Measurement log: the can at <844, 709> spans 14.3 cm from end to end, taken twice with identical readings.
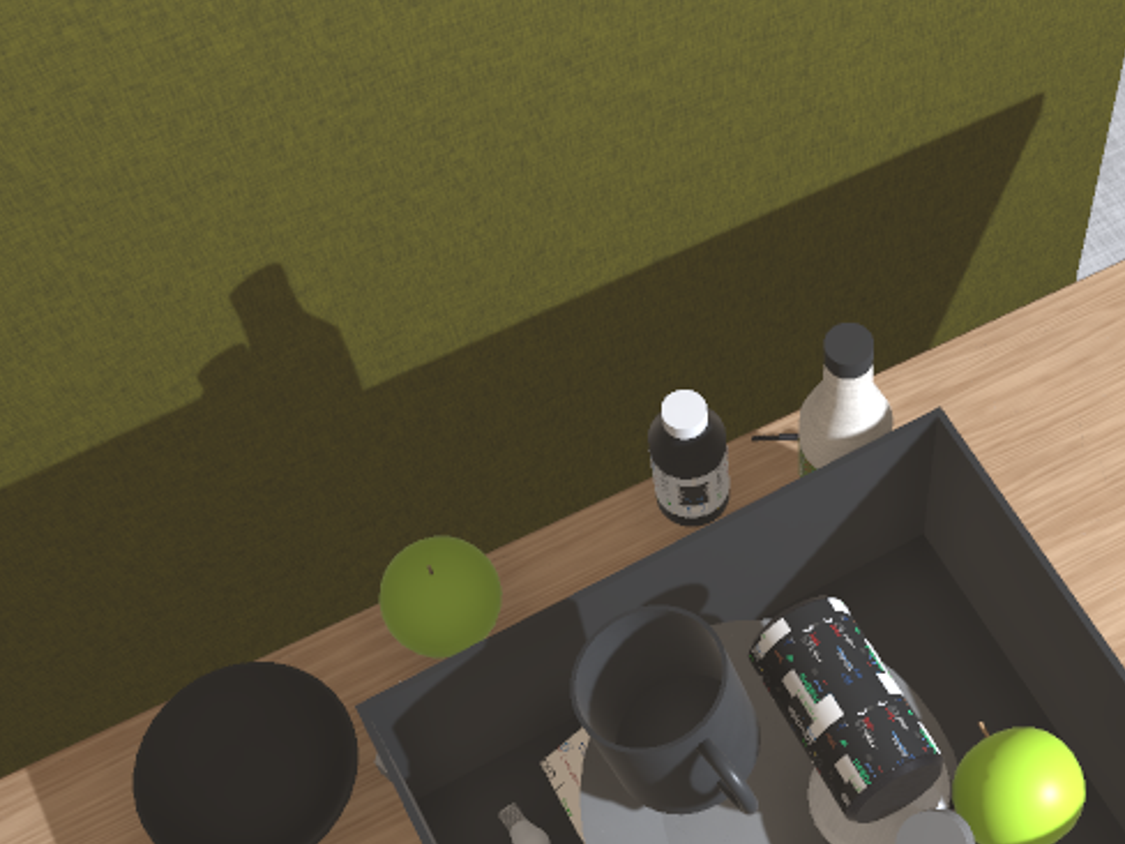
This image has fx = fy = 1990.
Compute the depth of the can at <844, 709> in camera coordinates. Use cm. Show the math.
Physical size = 14.3 cm, as given
Edge pixels: (781, 612), (905, 804)
Apparent size = √((905 - 781)² + (804 - 612)²) = 229 px
Distance from the camera = focal length · physical size / apparent size = 1990 · 14.3 / 229 = 124.3 cm
